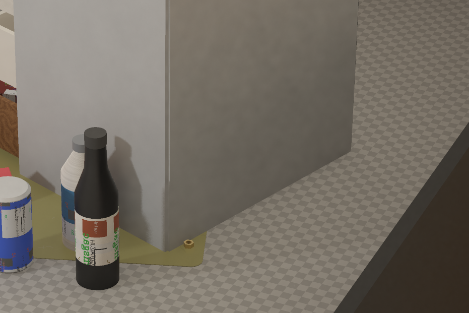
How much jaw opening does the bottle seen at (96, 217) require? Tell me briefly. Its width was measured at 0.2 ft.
I'll go with the given 0.2 ft.
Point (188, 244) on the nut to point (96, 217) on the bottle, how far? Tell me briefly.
Straight line: 0.7 ft.
